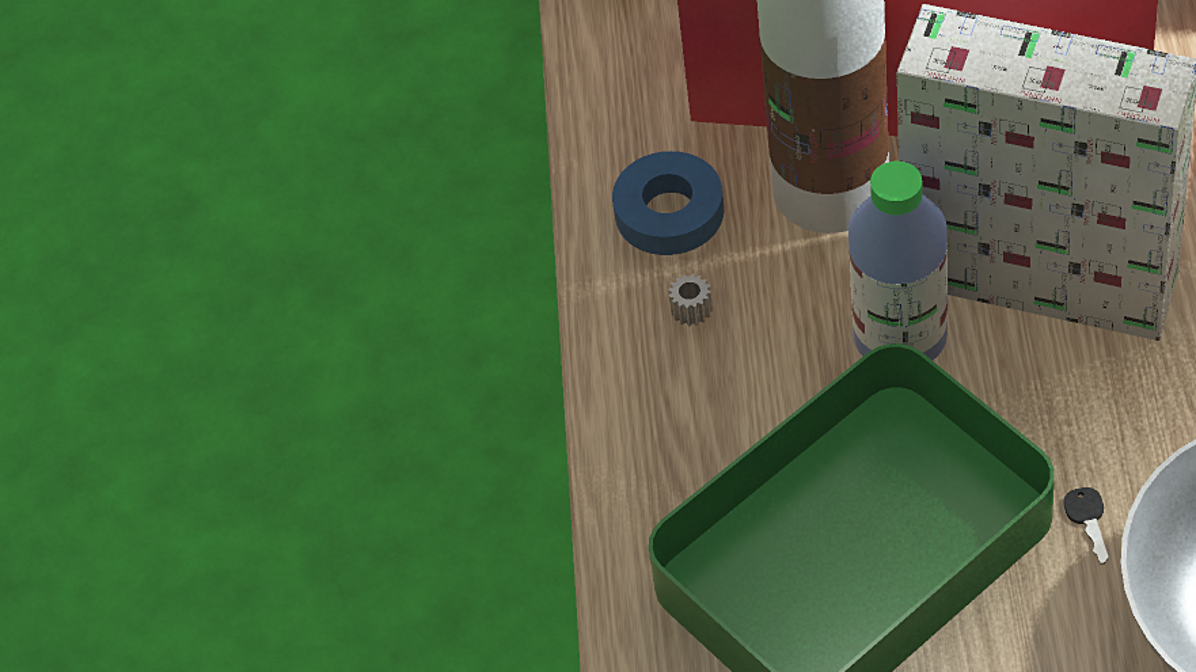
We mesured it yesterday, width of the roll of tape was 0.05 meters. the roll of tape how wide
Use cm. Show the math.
True size = 5.0 cm (from the question)
No estimate is needed, so the answer is 5.0 cm.
